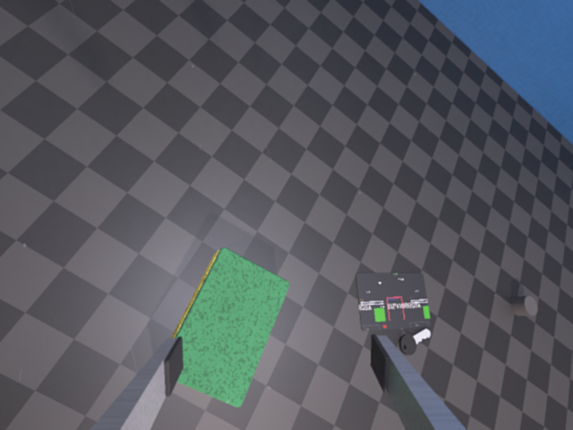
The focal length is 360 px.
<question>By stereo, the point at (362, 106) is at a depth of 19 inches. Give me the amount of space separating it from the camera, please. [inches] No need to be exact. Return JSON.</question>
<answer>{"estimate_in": 19}</answer>
